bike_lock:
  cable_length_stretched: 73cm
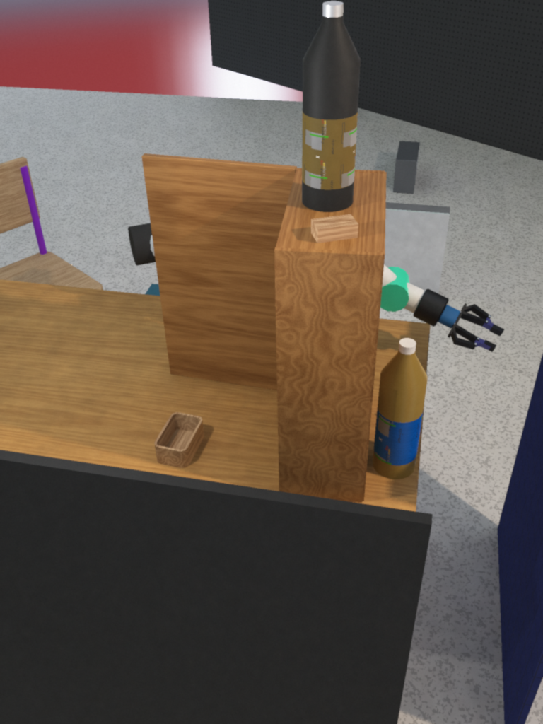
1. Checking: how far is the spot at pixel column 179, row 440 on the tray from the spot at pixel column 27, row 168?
About 159.2cm, straight-line.
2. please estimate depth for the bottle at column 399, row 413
137.3cm.
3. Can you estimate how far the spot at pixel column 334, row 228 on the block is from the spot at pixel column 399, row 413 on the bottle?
Around 41.7cm, point to point.
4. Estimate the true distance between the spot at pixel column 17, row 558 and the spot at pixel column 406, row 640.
Roughly 70.1cm in a straight line.
